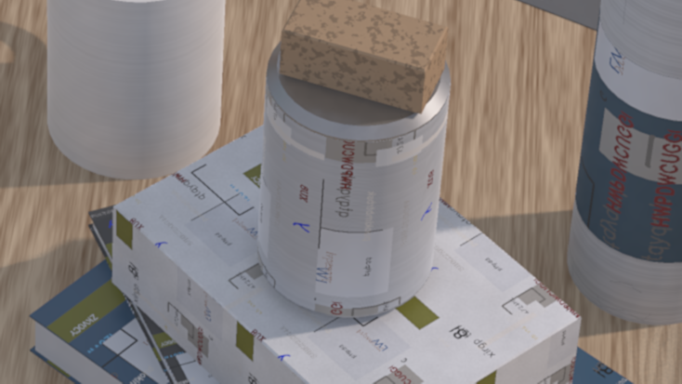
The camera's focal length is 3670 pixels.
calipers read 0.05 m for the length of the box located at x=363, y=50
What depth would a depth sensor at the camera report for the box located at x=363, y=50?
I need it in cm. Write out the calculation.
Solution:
Real size ≈ 5.0 cm (given)
Edges: (283, 27), (442, 72)
Apparent size = sqrt((442 - 283)^2 + (72 - 27)^2) = 165 px
Distance from the camera = focal length * real size / apparent size = 3670 * 5.0 / 165 = 111.2 cm
